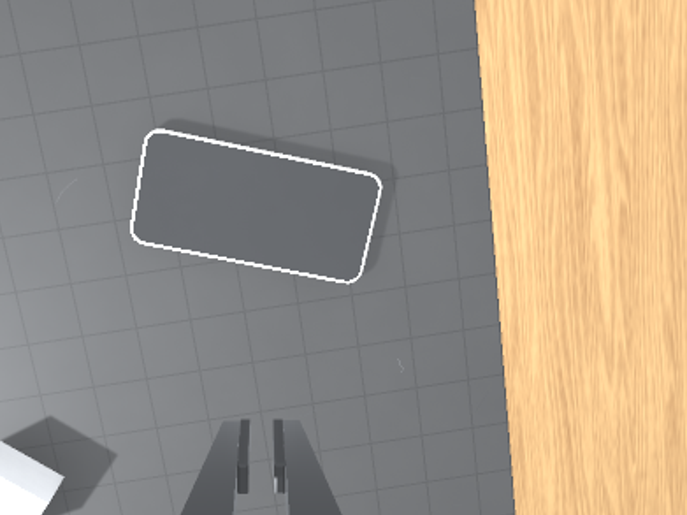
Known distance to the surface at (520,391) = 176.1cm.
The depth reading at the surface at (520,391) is 176.1cm.
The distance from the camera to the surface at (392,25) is 44.2cm.
